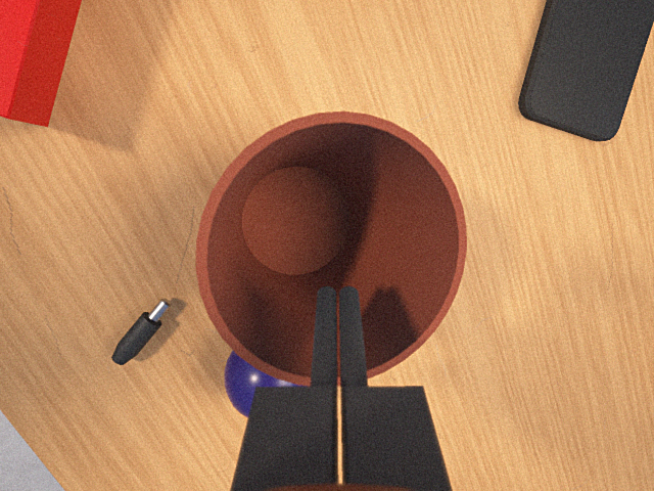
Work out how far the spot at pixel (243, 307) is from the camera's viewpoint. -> 13.5 centimetres
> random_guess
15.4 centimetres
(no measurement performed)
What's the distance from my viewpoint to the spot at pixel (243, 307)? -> 13.5 centimetres
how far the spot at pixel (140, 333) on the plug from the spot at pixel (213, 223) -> 9.9 centimetres
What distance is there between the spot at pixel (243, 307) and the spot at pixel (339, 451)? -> 14.3 centimetres
